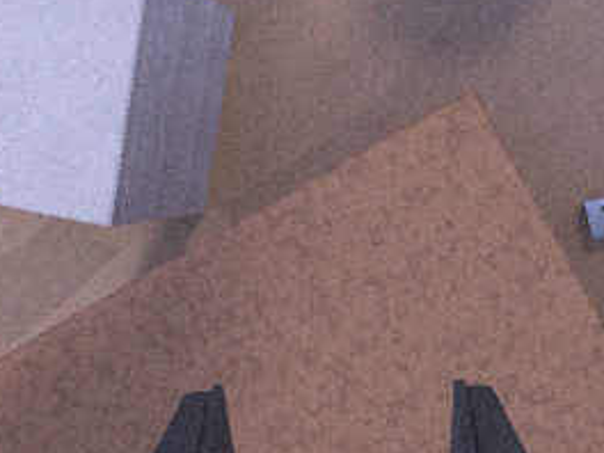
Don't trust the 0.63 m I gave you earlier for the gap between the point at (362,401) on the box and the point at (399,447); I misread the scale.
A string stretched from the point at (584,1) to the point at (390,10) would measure 0.062 m.
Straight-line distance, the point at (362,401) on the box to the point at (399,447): 0.013 m.
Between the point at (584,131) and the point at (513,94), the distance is 0.025 m.
